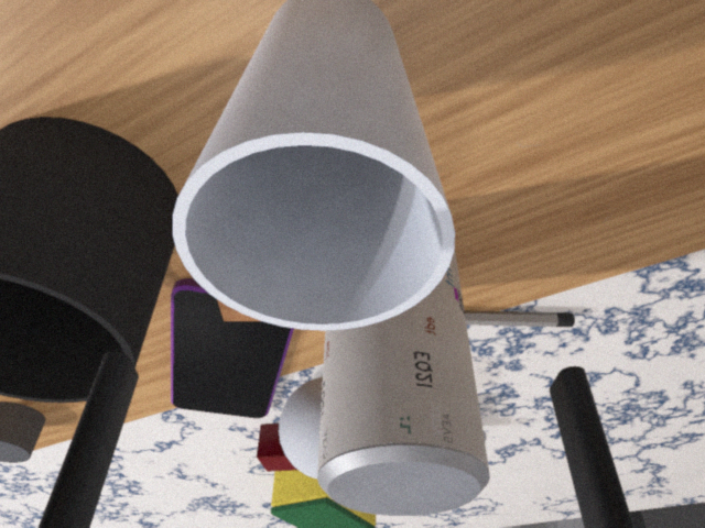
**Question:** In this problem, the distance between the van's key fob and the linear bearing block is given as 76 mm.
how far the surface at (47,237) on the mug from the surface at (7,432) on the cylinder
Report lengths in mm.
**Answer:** 297 mm

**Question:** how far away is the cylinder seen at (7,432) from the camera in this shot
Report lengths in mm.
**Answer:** 403 mm

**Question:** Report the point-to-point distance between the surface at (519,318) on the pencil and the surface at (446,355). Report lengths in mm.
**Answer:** 119 mm

